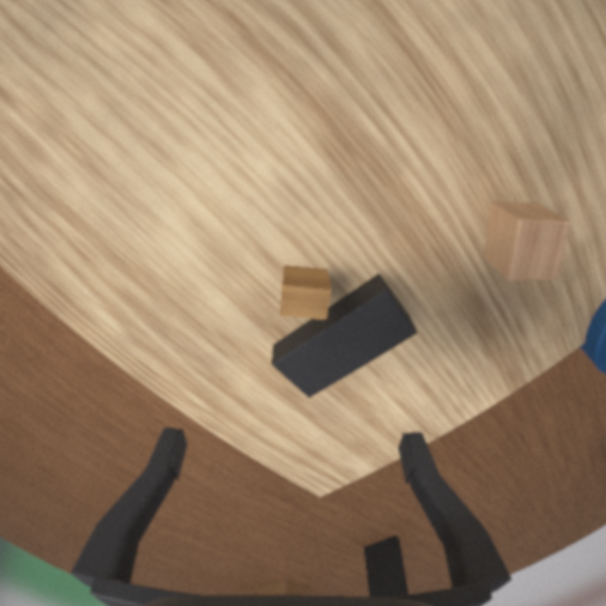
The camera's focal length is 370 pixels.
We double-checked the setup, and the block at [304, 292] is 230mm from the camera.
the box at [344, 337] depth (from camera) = 252mm
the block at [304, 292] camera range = 230mm
